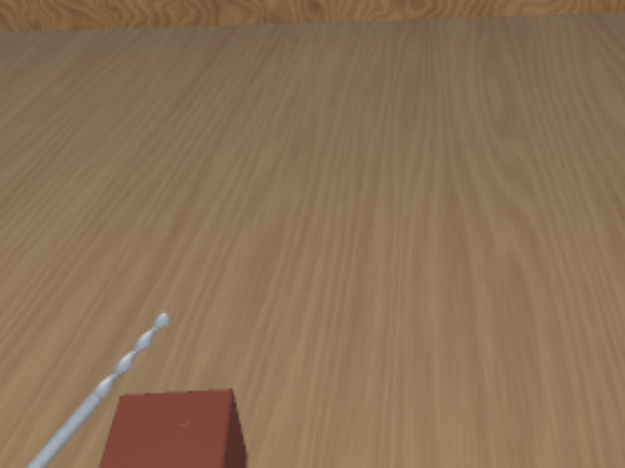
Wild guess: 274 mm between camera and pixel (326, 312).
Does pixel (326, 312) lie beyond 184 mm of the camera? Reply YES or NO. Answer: YES
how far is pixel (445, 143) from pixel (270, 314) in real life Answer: Close to 131 mm.
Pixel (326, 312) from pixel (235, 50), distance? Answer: Close to 255 mm.
